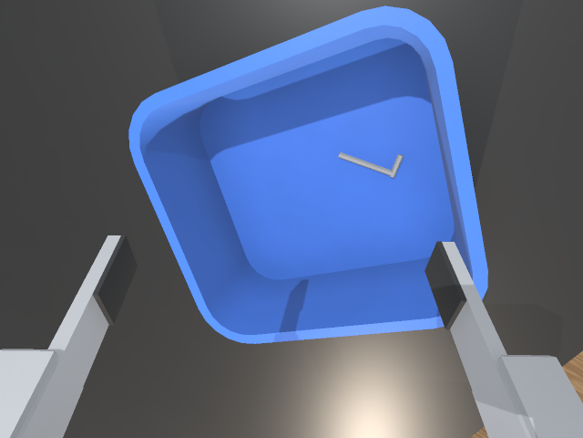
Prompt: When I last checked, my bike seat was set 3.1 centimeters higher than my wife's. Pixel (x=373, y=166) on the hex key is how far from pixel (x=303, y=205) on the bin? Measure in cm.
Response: It comes to 6.8 centimeters.

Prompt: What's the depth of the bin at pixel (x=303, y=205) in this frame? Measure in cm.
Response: I'd estimate 31.4 centimeters.

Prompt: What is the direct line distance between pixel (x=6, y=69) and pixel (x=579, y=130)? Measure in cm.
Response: I get 48.1 centimeters.

